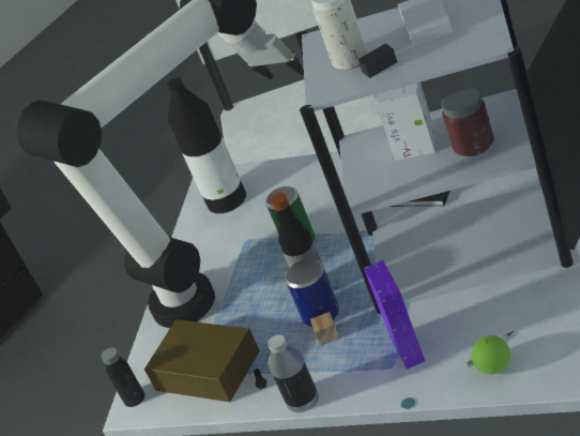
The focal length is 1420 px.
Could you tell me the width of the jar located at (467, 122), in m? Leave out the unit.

0.07

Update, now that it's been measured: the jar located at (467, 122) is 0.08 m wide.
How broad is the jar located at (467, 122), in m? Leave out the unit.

0.08

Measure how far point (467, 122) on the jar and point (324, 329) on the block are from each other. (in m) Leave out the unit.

0.52

